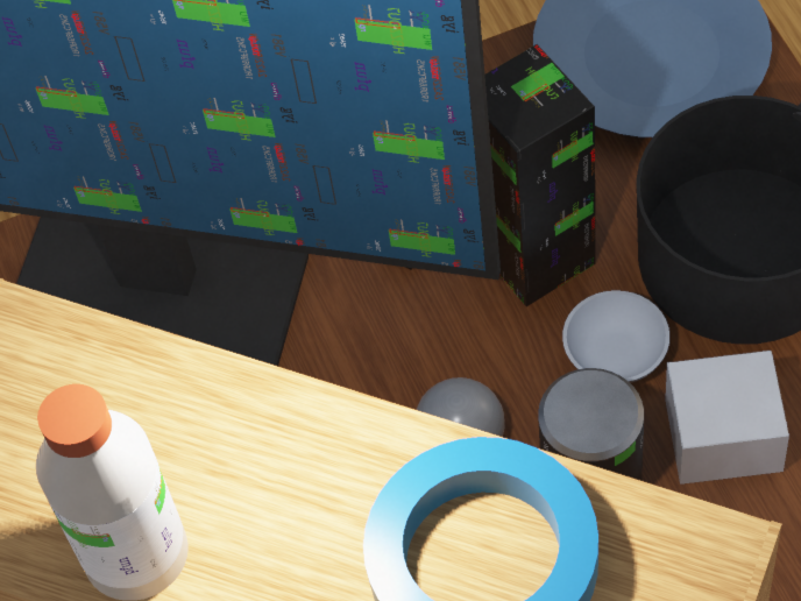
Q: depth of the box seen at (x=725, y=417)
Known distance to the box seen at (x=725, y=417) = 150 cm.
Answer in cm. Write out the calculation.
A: Depth = 150.0 cm (from the question)
Answer: 150.0 cm
